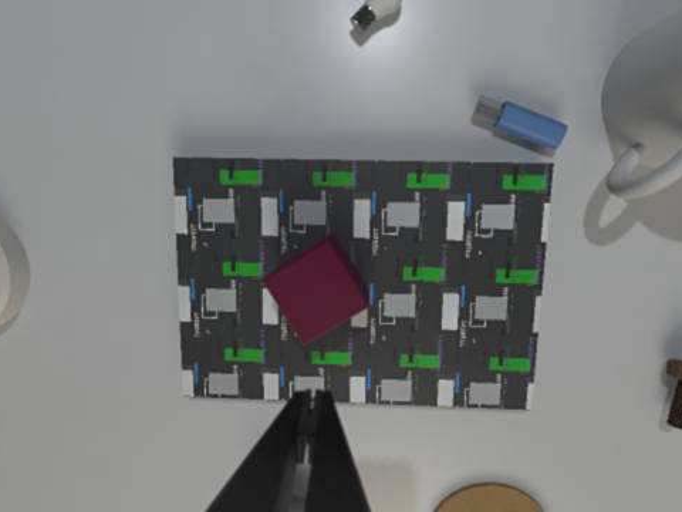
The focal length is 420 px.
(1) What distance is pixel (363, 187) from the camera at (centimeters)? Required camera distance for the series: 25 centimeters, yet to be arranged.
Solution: 26.2 centimeters
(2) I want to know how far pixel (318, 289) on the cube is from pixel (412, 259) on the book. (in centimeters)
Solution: 7 centimeters
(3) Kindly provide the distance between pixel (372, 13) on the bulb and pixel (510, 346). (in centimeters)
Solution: 22.1 centimeters
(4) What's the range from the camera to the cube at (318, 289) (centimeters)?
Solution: 22.9 centimeters
